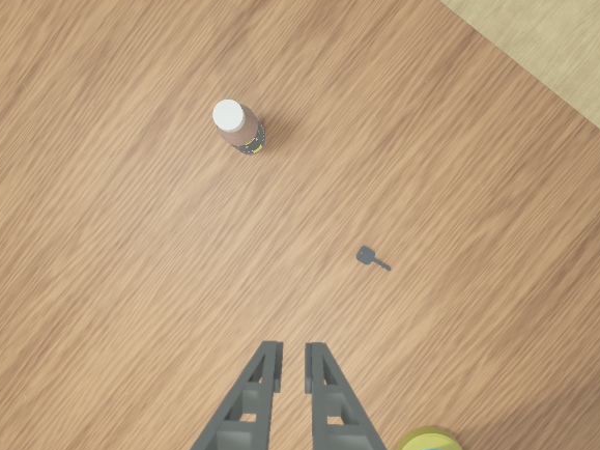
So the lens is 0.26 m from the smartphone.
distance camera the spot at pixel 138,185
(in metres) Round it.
About 0.55 m
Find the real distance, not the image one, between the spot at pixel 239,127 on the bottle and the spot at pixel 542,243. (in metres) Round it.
About 0.41 m
